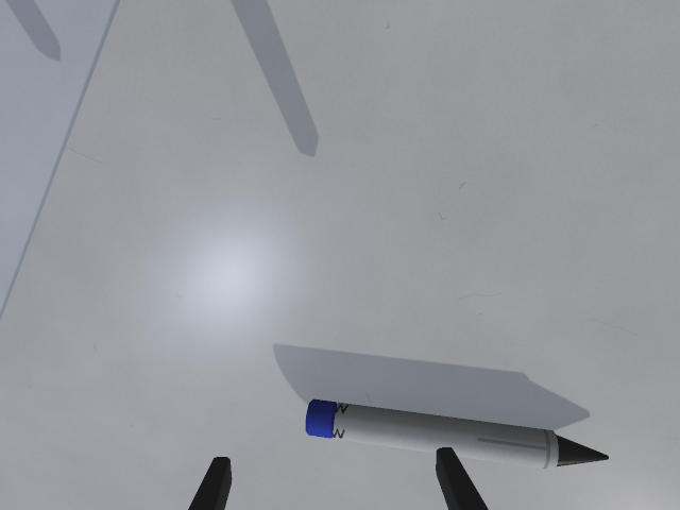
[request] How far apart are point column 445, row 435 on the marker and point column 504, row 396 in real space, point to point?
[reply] 0.9 inches.
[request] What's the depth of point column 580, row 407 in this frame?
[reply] 6.2 inches.
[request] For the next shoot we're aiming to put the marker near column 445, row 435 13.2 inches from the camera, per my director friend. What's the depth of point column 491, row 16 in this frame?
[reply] 4.6 inches.
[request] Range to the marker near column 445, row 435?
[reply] 6.2 inches.
